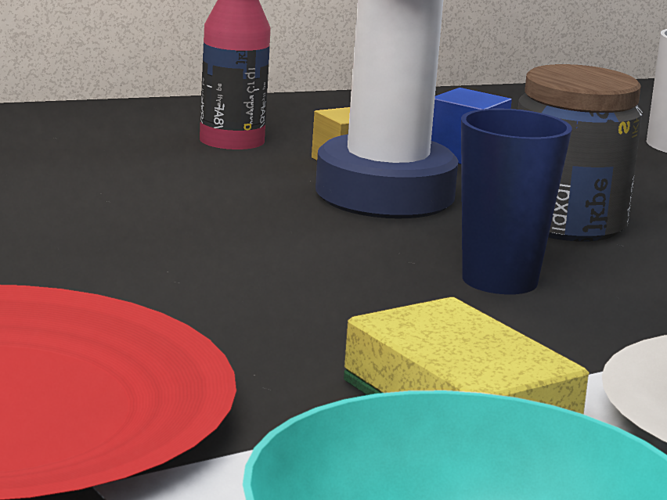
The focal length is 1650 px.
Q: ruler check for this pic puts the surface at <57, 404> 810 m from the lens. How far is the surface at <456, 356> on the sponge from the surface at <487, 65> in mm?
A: 727 mm.
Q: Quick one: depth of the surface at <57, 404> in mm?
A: Roughly 810 mm. The 810 m figure must have the wrong number or unit.
